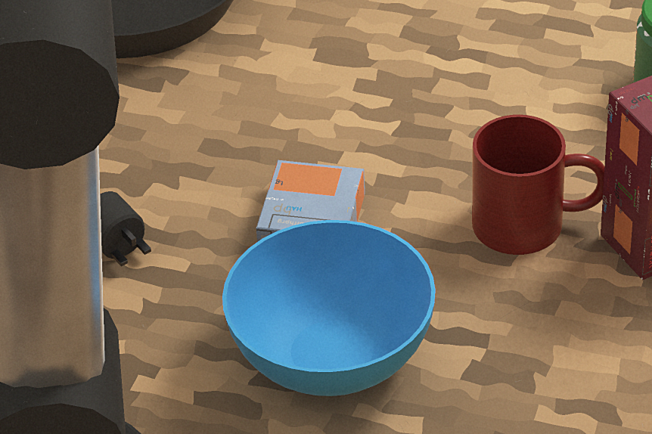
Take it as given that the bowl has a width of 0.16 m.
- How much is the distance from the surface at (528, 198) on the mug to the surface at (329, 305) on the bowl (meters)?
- Roughly 0.18 m
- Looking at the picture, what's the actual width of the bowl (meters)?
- 0.16 m
